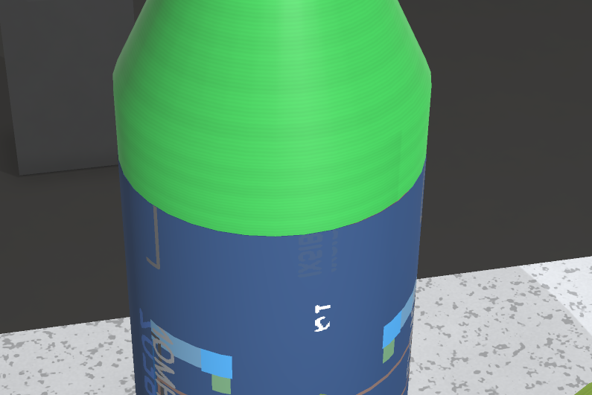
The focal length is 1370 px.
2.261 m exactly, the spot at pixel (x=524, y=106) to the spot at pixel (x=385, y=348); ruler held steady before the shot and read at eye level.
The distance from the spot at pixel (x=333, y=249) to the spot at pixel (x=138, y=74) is 0.052 m.
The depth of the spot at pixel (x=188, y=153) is 0.262 m.
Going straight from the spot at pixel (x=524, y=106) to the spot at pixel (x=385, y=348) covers 2.261 m.
